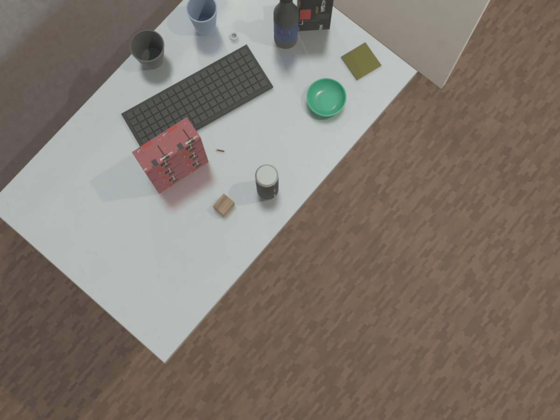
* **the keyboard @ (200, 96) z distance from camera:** 2 metres
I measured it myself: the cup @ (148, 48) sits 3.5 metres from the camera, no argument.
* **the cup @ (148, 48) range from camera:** 3.5 metres
